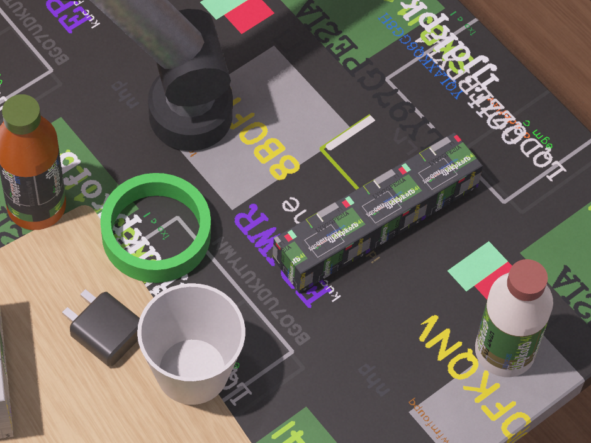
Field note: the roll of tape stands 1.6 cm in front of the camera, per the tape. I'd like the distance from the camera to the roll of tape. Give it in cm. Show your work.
1.6 cm can't be right, so I'll go by the picture.
Physical size ≈ 9.3 cm
Opposite edges: (101, 227), (210, 227)
Size in the image = 210 - 101 = 109 px
Focal length ≈ 1910 px
Distance from the camera = focal length · physical size / size in the image = 1910 · 9.3 / 109 = 163.0 cm
